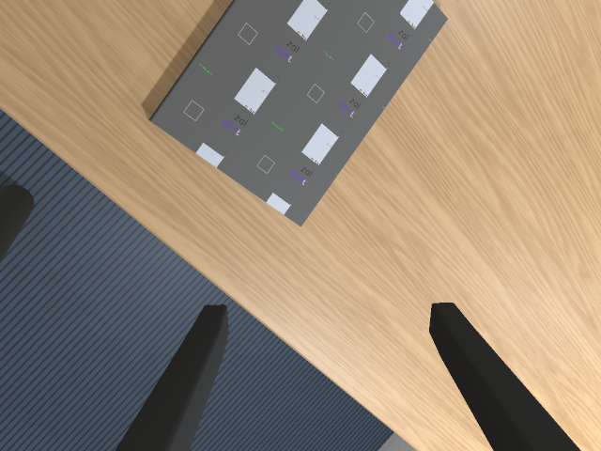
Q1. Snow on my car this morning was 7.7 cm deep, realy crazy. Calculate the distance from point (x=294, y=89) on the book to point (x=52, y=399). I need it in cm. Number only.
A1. 133

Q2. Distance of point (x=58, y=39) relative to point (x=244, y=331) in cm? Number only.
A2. 126.8

